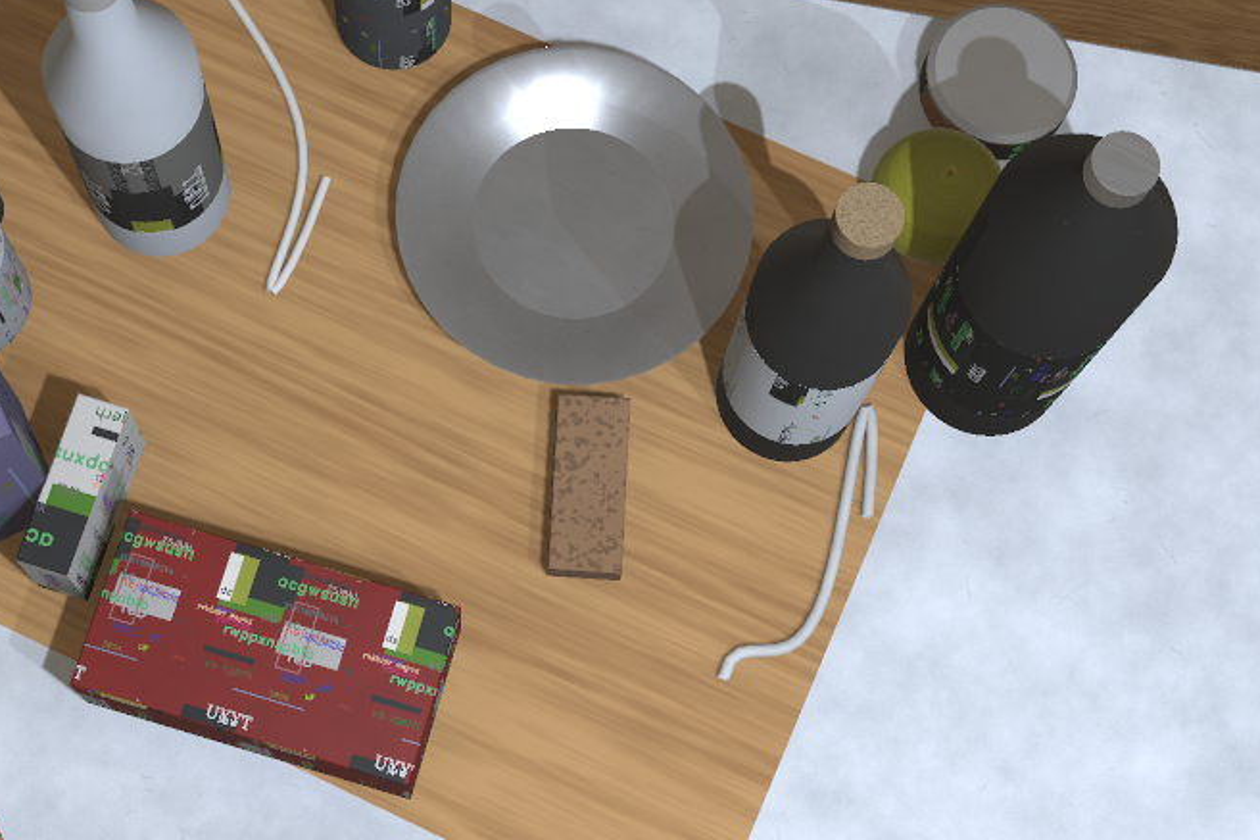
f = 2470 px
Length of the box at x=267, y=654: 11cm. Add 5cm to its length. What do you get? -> It works out to 16cm.
